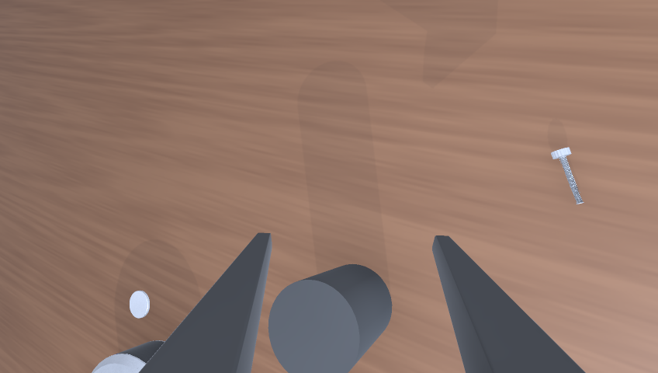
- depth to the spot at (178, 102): 25.9 cm
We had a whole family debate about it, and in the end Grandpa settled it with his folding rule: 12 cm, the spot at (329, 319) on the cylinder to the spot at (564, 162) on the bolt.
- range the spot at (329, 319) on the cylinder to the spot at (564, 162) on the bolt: 12 cm
